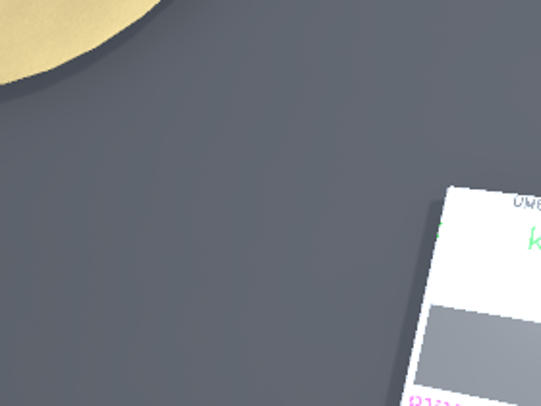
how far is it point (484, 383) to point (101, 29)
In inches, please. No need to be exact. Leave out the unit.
8
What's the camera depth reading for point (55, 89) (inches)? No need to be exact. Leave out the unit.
17
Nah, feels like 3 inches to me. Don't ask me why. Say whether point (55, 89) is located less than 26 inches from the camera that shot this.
Yep.
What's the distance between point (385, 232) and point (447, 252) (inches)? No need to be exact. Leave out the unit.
1
